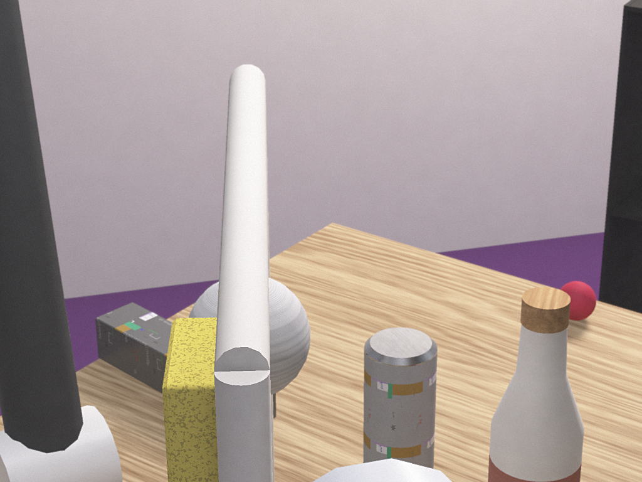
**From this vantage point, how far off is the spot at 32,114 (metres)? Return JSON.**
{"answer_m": 0.888}

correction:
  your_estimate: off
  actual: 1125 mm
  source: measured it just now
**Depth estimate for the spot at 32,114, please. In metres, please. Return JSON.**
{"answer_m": 1.125}

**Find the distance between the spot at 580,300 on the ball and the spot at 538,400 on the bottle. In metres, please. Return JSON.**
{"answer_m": 0.558}

